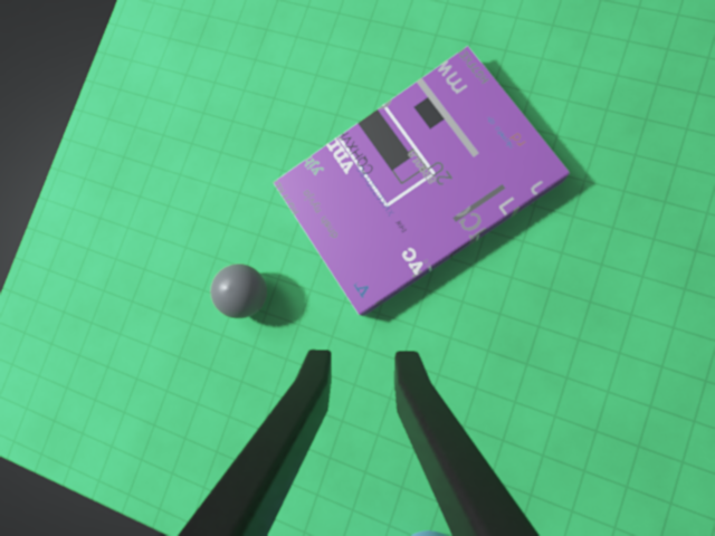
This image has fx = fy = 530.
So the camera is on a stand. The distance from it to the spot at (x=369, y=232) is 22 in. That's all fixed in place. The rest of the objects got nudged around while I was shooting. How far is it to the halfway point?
11 in.
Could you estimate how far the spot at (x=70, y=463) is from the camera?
24.1 in.
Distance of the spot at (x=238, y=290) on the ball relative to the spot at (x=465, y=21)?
15.5 in.
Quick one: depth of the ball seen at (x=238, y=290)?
21.4 in.
